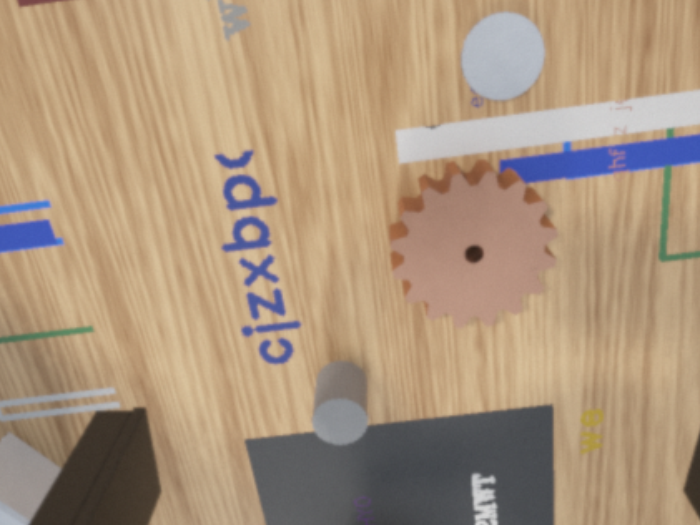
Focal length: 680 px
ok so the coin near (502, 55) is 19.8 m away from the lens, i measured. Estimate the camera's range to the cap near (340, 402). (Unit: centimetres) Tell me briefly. The camera is 21.6 cm from the cap near (340, 402).
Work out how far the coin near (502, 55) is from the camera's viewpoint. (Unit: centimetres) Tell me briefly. 19.8 m can't be right. It looks like about 19.8 cm.
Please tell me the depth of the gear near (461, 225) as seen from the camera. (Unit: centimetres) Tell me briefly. 20.3 cm.
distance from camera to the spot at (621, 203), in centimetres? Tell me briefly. The spot at (621, 203) sits about 21.6 cm away.
